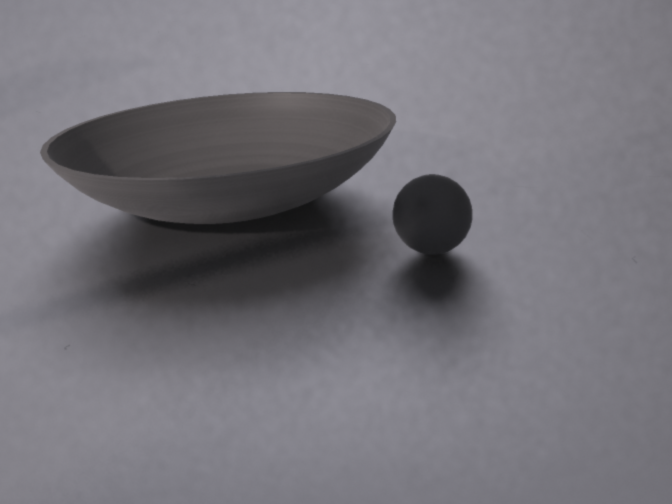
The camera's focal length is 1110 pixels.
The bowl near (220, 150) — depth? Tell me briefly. About 59.8 centimeters.
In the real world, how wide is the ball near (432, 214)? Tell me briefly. Around 3.2 centimeters across.
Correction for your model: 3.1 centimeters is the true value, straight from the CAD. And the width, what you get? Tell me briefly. 3.1 centimeters wide.
